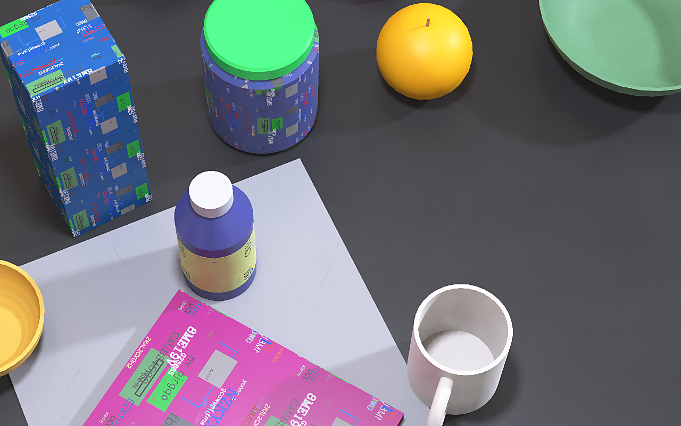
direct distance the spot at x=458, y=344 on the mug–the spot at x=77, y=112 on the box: 32.7 cm
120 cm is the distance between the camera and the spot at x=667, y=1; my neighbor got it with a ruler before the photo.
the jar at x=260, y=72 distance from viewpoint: 102.9 cm
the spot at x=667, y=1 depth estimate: 120 cm
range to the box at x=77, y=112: 95.8 cm
